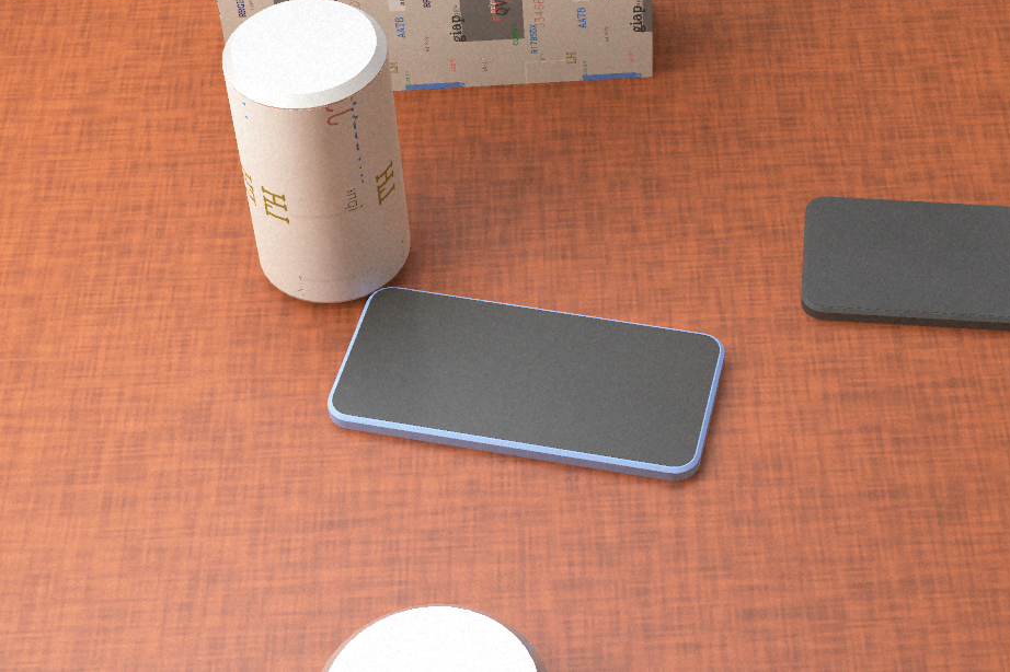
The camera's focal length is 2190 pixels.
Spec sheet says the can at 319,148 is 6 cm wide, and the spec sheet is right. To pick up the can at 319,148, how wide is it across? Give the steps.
True size = 6.0 cm (your figure)
So the width is 6.0 cm.
